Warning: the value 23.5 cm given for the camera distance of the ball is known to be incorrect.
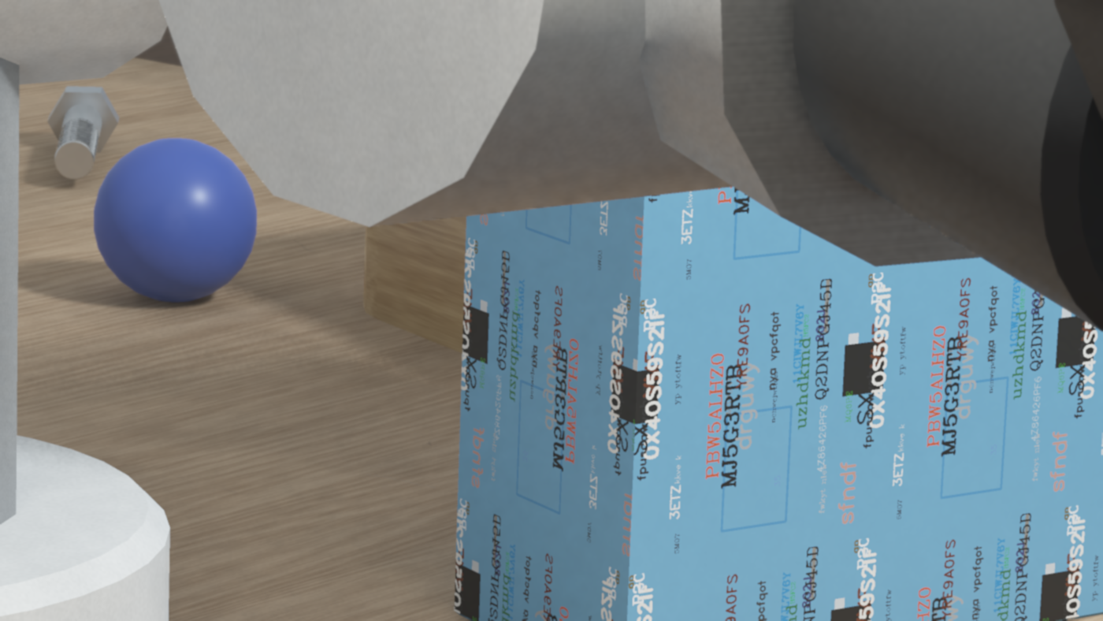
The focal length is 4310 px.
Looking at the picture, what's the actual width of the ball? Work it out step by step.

Distance from the camera ≈ 111.9 cm
Opposite edges: (94, 219), (256, 219)
Apparent size = 256 − 94 = 162 px
True size = distance from the camera × apparent size ÷ focal length = 111.9 × 162 ÷ 4310 = 4.2 cm
